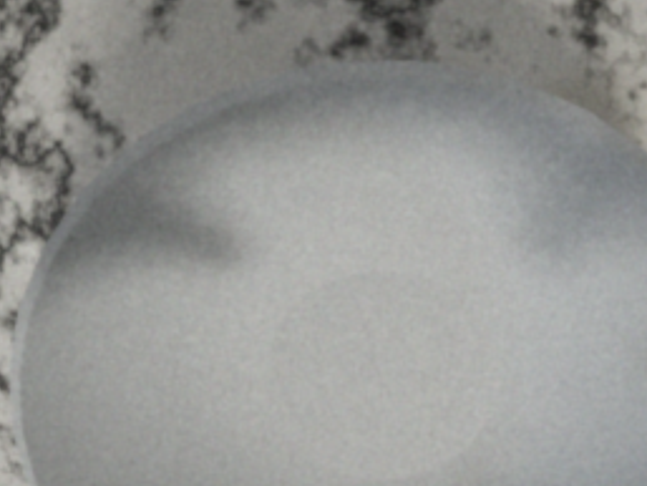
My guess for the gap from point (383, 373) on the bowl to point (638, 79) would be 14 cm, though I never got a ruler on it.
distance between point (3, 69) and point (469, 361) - 18 cm
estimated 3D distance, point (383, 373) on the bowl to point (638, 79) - 12 cm
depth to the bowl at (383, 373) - 17 cm
